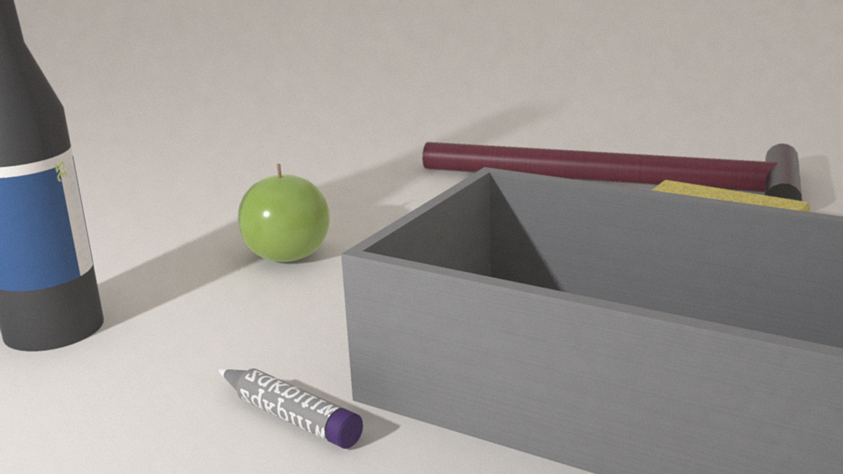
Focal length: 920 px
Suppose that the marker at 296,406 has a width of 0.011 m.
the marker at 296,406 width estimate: 0.011 m
